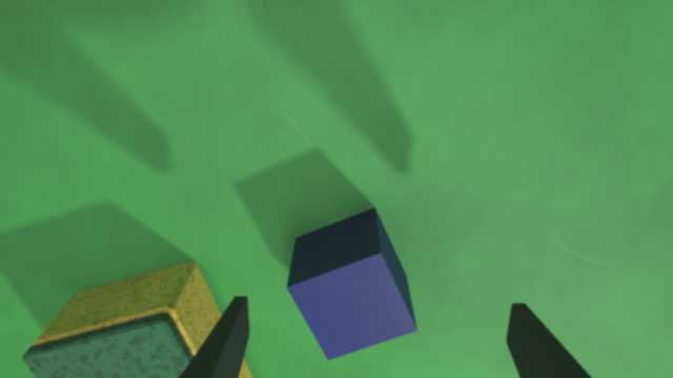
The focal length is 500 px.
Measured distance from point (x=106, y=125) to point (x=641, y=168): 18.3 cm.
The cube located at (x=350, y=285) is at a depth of 15.5 cm.
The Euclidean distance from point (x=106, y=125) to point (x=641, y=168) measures 18.3 cm.
